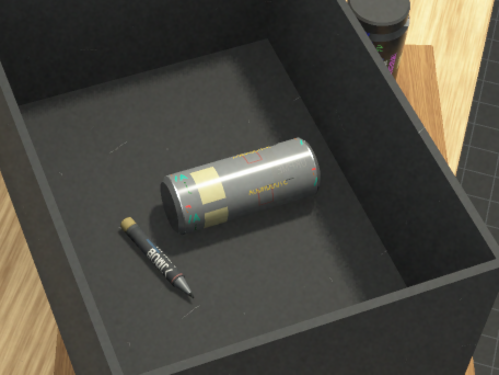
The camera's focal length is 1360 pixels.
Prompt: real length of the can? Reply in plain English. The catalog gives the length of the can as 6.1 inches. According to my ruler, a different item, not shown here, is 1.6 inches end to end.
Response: It's 6.1 inches long.

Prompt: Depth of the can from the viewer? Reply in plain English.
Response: It's 51.3 inches away.

